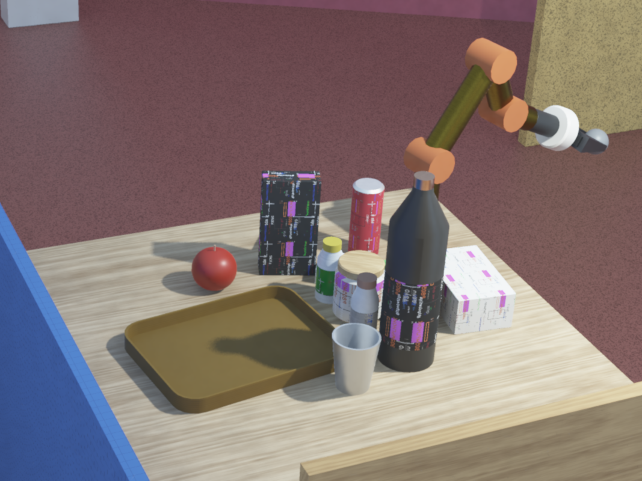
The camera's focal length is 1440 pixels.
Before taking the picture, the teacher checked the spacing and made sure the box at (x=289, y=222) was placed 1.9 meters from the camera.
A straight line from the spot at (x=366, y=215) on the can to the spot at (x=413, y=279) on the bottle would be 0.28 meters long.
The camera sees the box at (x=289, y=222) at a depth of 1.9 meters.
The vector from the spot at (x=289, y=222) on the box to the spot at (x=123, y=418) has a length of 0.39 meters.
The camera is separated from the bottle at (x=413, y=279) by 1.69 meters.
